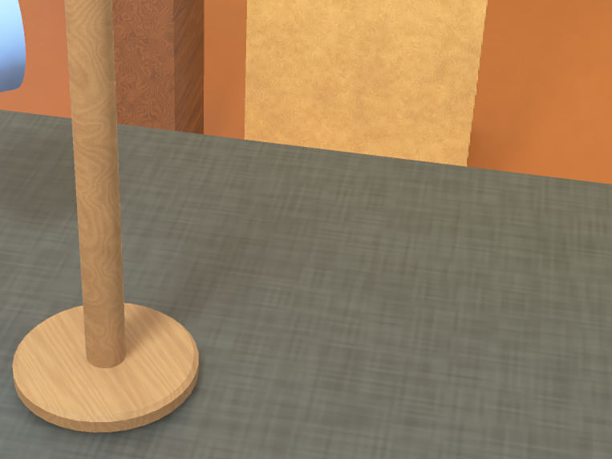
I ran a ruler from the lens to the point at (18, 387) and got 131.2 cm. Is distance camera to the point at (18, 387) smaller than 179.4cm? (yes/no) Yes.
